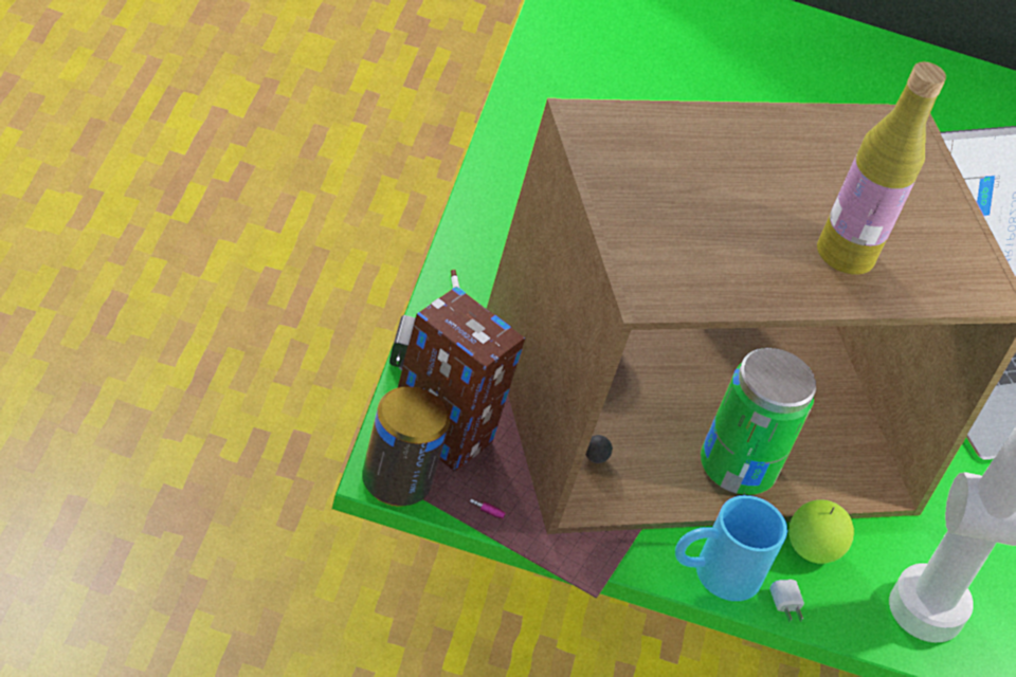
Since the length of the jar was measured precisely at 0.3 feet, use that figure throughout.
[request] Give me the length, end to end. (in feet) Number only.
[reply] 0.3
